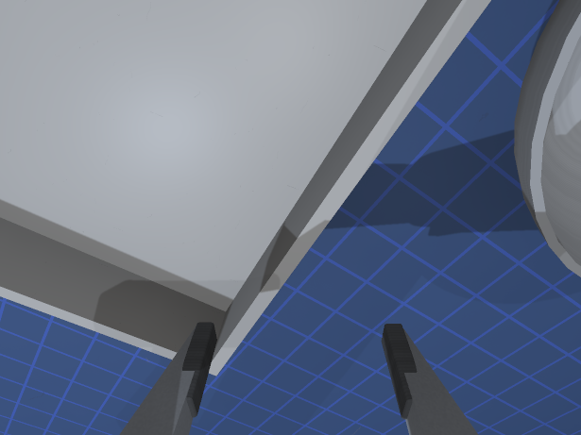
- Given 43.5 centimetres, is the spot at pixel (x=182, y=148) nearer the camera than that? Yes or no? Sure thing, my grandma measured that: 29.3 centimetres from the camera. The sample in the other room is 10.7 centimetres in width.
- yes
